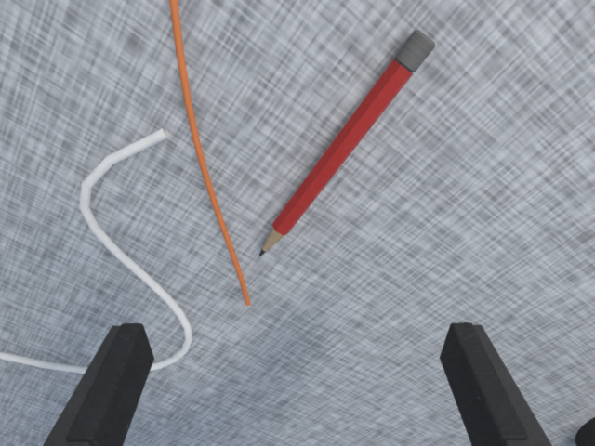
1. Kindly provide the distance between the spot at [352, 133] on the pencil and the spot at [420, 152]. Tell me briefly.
It comes to 37 mm.
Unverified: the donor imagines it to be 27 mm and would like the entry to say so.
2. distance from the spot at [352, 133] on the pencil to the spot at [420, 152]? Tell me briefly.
Approximately 37 mm.
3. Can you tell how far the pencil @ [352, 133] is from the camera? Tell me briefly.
Estimated at 164 mm.
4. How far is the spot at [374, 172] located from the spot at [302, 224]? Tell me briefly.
About 47 mm, straight-line.
